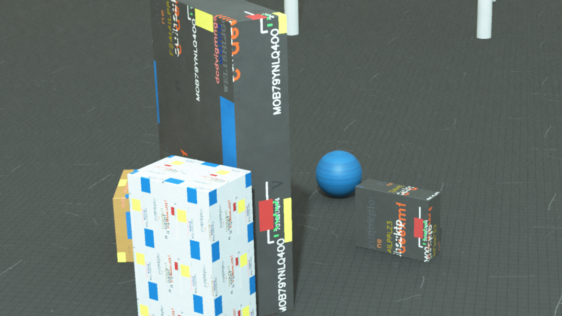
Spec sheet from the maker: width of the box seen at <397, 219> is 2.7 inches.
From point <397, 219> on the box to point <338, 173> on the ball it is 5 inches.
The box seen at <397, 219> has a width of 2.7 inches.
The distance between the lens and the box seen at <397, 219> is 34.4 inches.
